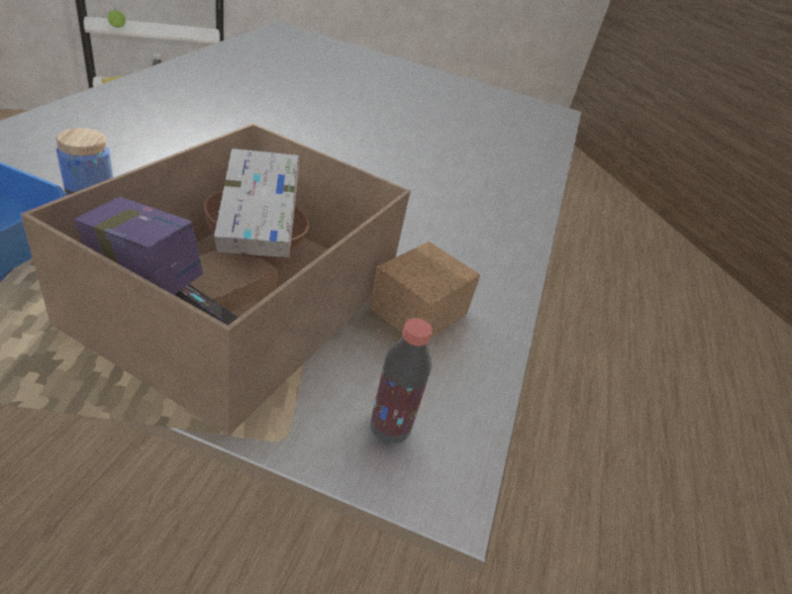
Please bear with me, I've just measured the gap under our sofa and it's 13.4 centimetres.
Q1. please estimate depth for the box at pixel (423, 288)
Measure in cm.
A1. 81.6 centimetres

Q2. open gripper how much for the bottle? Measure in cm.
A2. 5.2 centimetres

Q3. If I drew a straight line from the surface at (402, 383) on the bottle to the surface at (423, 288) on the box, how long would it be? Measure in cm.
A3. 21.8 centimetres

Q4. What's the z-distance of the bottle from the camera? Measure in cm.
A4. 63.1 centimetres

